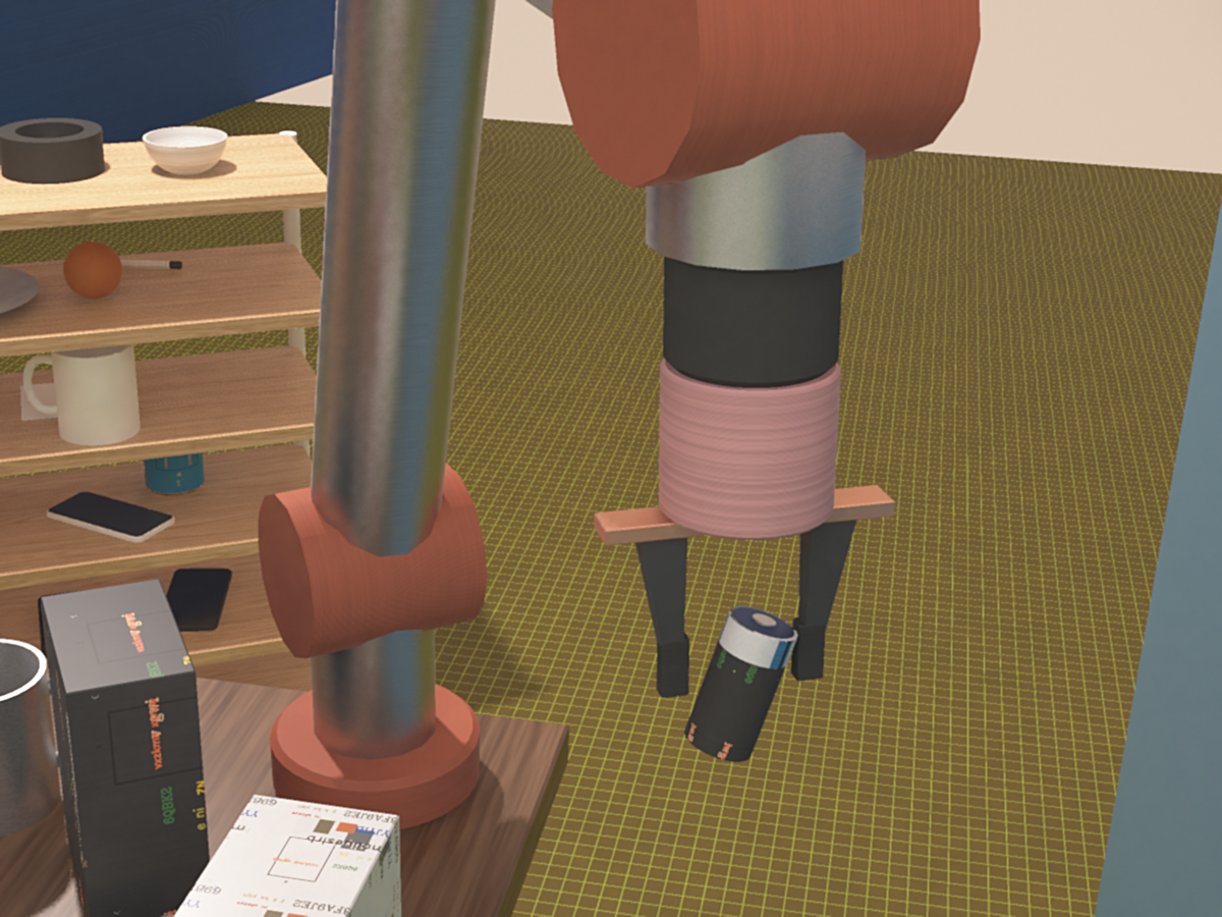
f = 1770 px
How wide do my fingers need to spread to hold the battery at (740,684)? I'd estimate 2.5 cm.
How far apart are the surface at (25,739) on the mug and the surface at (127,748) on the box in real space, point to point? About 14.4 cm apart.
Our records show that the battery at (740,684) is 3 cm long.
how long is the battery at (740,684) It's 3 cm long.
